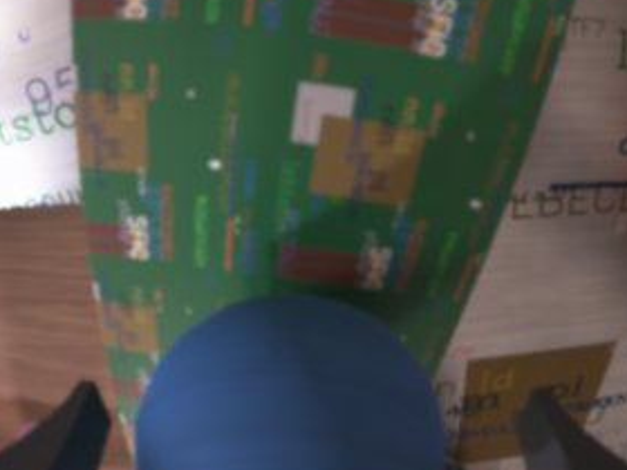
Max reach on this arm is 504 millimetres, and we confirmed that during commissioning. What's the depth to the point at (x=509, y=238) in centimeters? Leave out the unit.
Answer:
21.8
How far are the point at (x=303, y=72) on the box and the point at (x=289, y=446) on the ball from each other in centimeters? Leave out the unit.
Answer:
6.6
